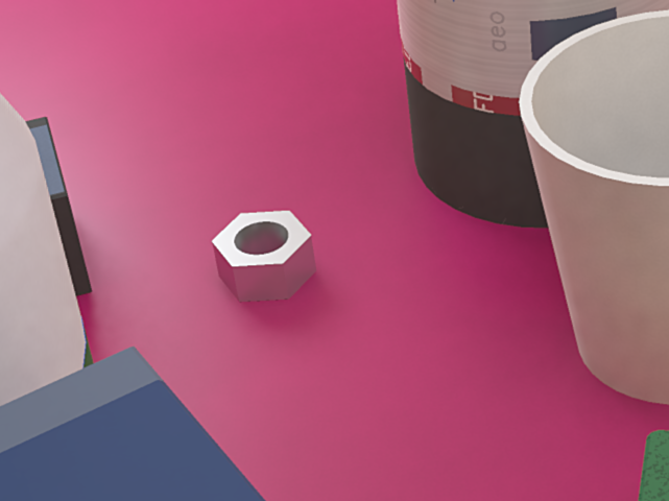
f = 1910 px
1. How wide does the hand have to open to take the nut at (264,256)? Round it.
3 cm
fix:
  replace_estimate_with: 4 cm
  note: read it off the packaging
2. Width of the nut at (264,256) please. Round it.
4 cm
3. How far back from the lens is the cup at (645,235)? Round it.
64 cm
